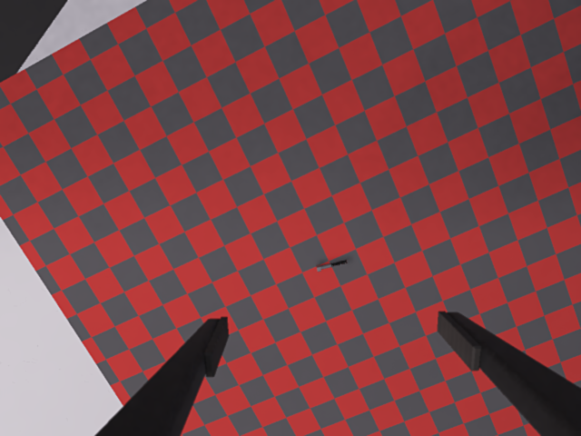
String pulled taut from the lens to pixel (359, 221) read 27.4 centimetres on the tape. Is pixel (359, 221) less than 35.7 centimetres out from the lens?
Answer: Yes
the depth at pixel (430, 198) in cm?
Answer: That's 26.9 centimetres.
